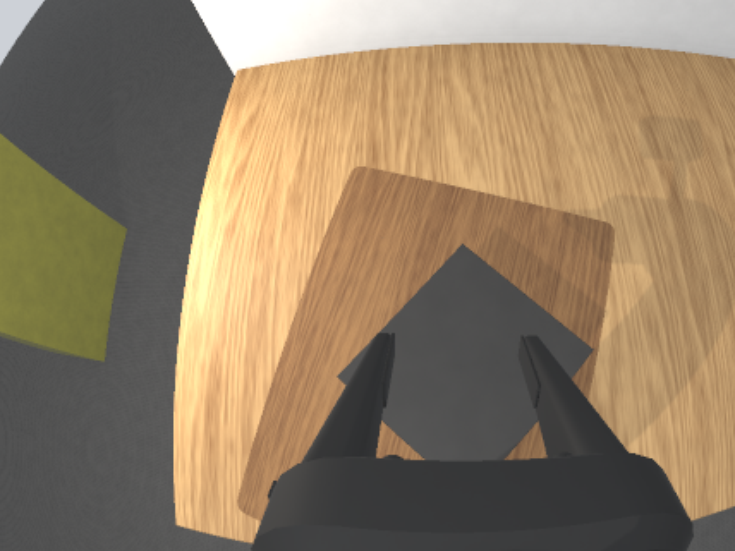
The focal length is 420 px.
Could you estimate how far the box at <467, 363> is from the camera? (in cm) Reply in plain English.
The depth is 36 cm.
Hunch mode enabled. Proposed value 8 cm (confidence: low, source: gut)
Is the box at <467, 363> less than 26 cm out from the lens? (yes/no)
no
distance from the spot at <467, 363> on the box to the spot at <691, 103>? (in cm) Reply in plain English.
Roughly 56 cm in a straight line.
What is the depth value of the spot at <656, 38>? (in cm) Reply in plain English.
Close to 51 cm.
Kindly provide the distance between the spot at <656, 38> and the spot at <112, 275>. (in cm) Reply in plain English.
~198 cm
